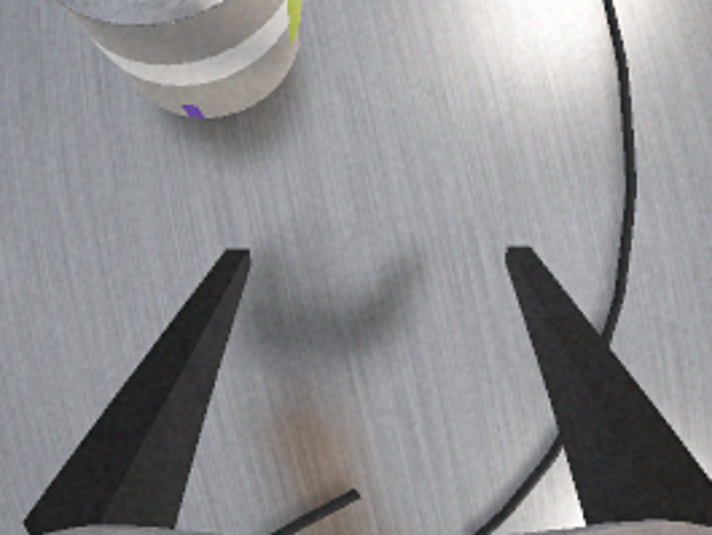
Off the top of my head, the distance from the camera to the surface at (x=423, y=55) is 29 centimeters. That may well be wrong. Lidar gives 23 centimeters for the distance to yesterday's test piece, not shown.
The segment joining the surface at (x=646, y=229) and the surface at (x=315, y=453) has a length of 17 centimeters.
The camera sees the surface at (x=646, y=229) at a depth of 25 centimeters.
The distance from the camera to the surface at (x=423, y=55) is 24 centimeters.
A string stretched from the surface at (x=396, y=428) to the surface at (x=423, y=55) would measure 15 centimeters.
